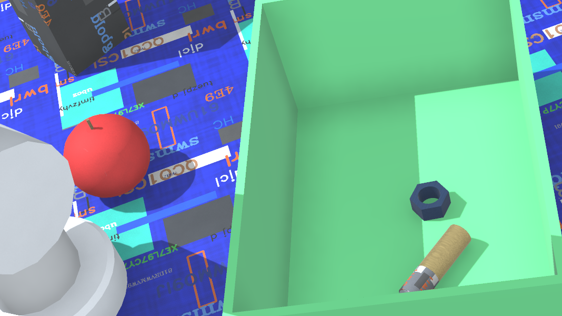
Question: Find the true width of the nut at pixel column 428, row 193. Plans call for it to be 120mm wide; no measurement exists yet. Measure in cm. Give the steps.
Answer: Distance from the camera ≈ 76.3 cm
Edges: (411, 204), (449, 197)
Span in pixels = sqrt((449 - 411)^2 + (204 - 197)^2) = 39 px
Focal length ≈ 1030 px
True span = distance from the camera * span in pixels / focal length = 76.3 * 39 / 1030 = 2.9 cm
